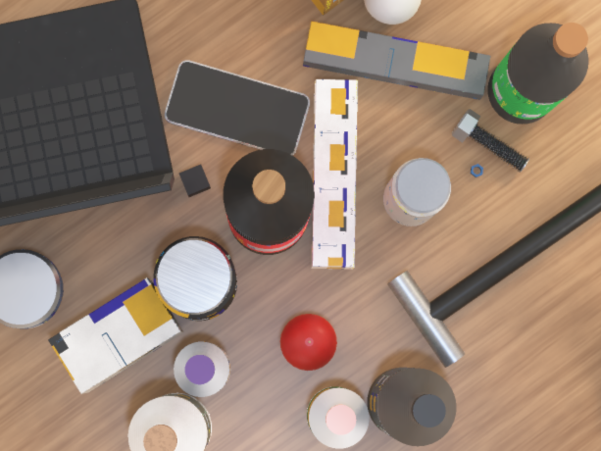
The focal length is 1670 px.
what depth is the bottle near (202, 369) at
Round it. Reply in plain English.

6 feet or so.

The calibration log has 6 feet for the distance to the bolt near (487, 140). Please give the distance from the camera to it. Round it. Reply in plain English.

From what you told me, 6 feet.

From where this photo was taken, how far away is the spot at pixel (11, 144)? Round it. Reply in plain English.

The depth is 6 feet.

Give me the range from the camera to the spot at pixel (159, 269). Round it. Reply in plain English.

That's 6 feet.

